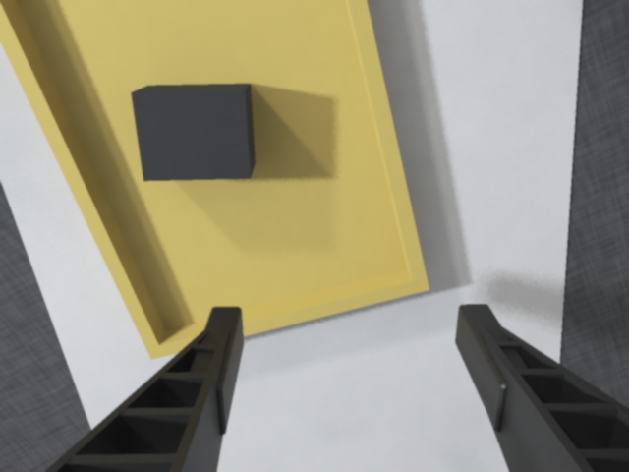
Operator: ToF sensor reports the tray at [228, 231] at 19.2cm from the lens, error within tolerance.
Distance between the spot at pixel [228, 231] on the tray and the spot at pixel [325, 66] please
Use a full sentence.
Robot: As the crow flies, the spot at pixel [228, 231] on the tray to the spot at pixel [325, 66] is 6.7cm.
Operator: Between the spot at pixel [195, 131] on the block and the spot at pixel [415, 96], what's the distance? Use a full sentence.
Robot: Going straight from the spot at pixel [195, 131] on the block to the spot at pixel [415, 96] covers 7.4cm.
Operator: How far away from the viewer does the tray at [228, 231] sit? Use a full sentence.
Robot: Relative to the camera, the tray at [228, 231] sits at a depth of 19.2cm.
